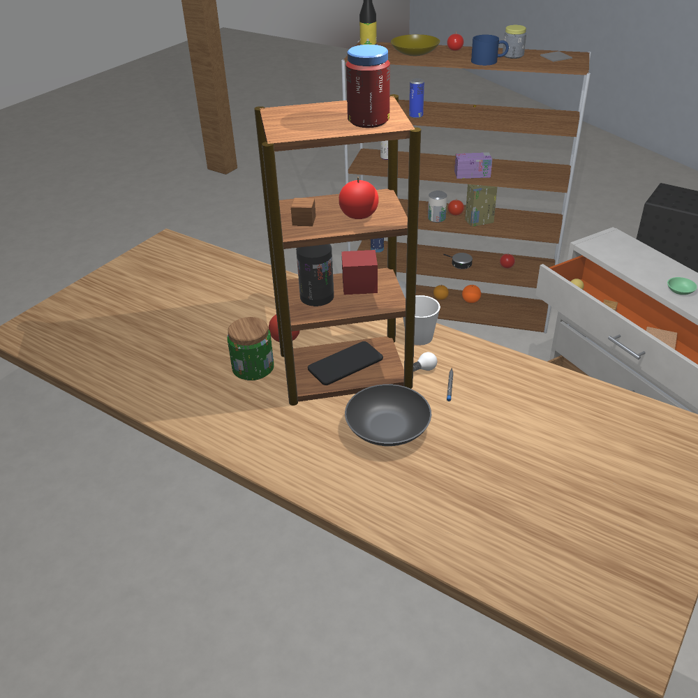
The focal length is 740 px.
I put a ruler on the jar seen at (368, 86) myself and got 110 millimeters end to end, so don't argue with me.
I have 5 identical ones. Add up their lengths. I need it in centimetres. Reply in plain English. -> That comes to 55 cm.
